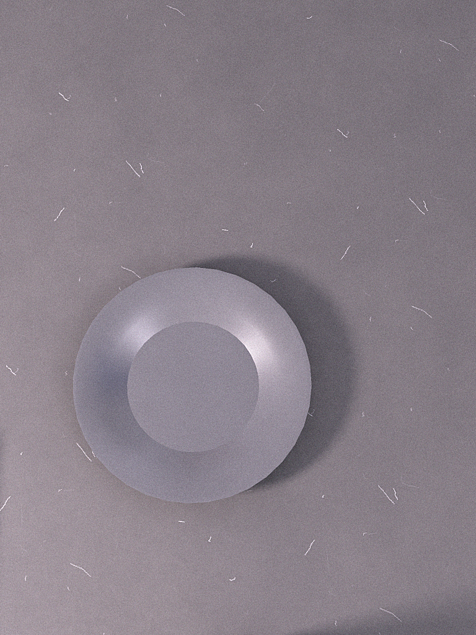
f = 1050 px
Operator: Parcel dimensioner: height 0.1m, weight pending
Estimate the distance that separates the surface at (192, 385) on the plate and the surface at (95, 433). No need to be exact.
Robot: 0.08m
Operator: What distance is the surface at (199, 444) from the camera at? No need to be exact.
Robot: Around 0.75m.
